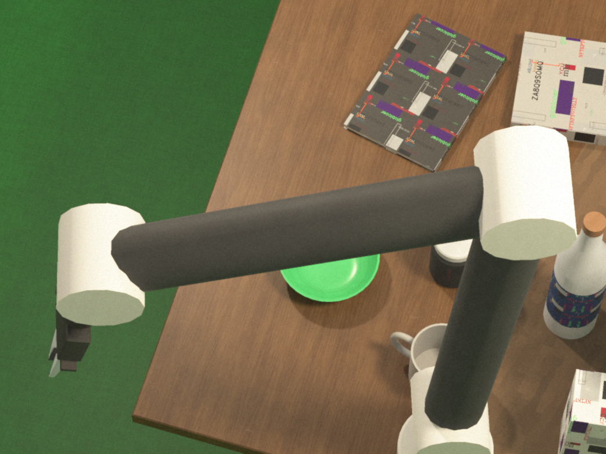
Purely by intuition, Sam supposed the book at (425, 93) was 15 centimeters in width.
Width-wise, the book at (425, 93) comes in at 16 centimeters.
